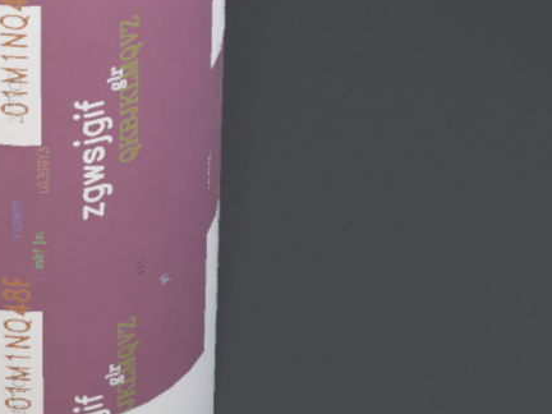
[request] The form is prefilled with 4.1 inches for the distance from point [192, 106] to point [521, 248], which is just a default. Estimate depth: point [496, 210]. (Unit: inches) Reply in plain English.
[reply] The range from the camera to point [496, 210] is 39.3 inches.
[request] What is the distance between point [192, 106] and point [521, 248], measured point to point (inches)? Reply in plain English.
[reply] In the real scene, point [192, 106] and point [521, 248] are separated by 6.3 inches, point to point.
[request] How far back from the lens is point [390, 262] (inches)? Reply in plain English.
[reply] The camera is separated from point [390, 262] by 38.7 inches.
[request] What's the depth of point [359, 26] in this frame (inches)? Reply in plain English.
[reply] The z-distance from the camera to point [359, 26] is 41.3 inches.
